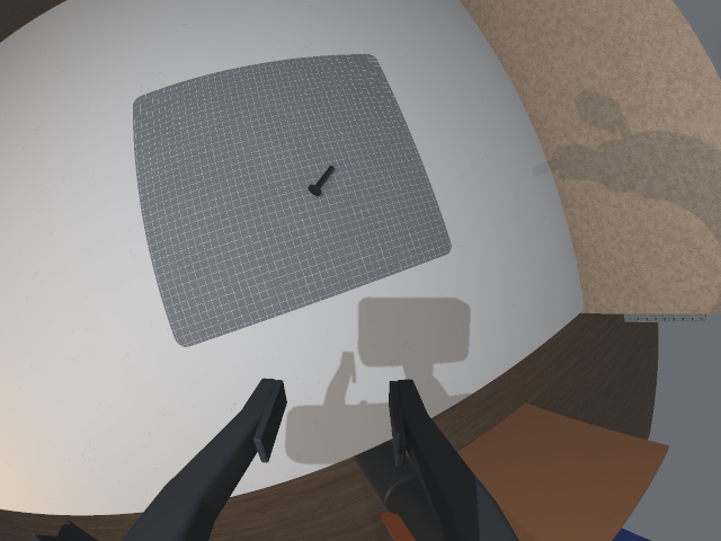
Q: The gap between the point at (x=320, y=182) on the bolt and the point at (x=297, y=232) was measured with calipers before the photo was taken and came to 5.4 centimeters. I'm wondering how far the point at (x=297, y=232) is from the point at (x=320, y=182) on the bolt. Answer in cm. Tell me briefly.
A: It's 5.4 centimeters, as stated.
